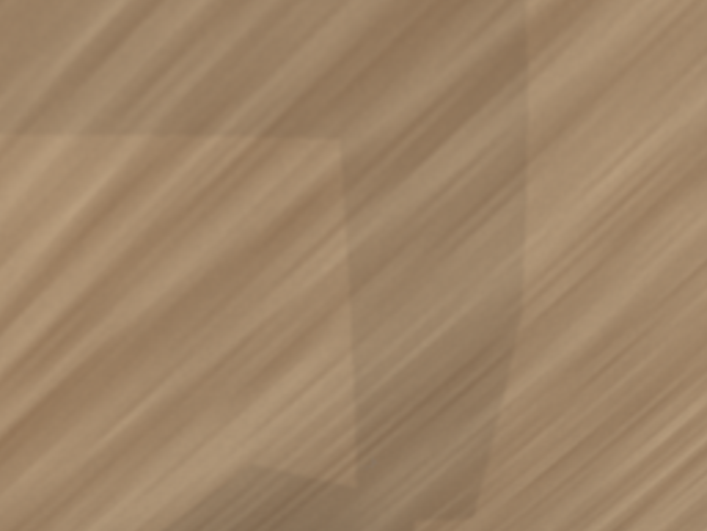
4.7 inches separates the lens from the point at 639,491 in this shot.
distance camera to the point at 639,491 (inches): 4.7
